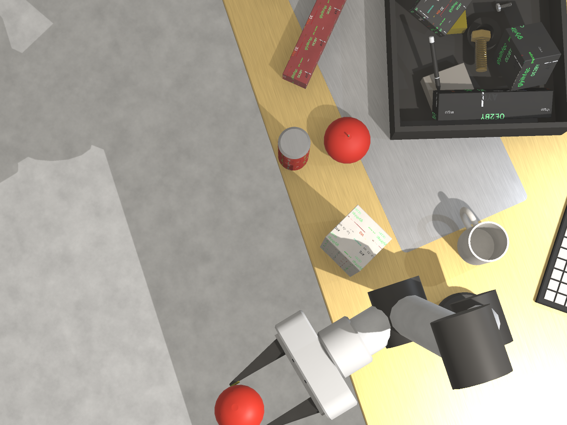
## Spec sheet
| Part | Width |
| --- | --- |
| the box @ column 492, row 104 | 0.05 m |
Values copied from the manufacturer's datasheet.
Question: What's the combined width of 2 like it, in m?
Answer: That would be 0.1 m.

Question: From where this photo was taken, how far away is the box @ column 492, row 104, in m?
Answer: It's 1.66 m away.

